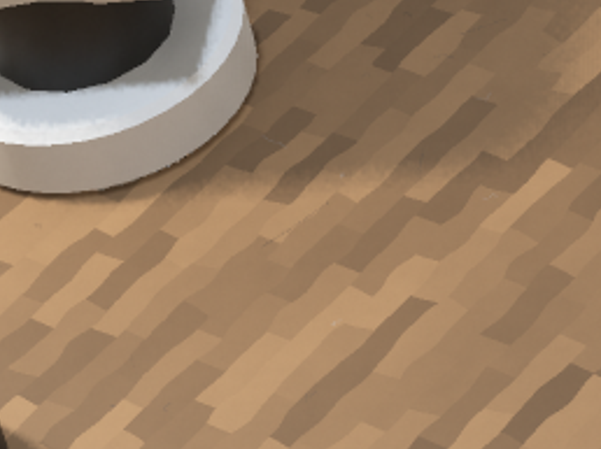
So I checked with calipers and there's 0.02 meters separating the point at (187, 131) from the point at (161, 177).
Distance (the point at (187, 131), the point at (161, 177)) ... 0.02 meters.
